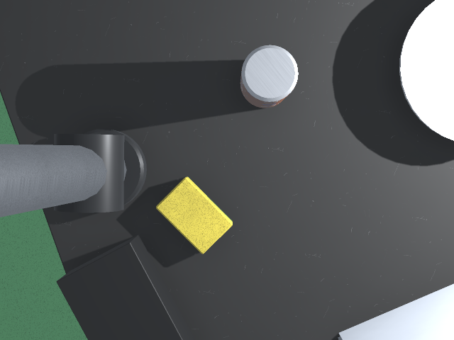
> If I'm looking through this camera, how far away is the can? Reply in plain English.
0.742 m, roughly.
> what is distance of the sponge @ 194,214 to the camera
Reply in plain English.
Depth: 0.842 m.
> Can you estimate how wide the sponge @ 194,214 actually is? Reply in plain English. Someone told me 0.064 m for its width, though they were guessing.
I'd put it at 0.059 m.
